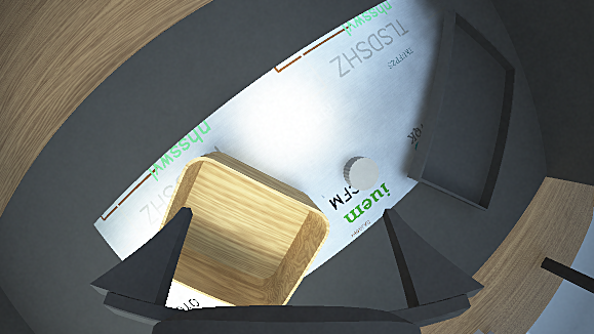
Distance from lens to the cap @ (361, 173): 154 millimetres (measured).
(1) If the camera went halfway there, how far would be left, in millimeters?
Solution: Going by the figure you gave, it's 77 millimetres.
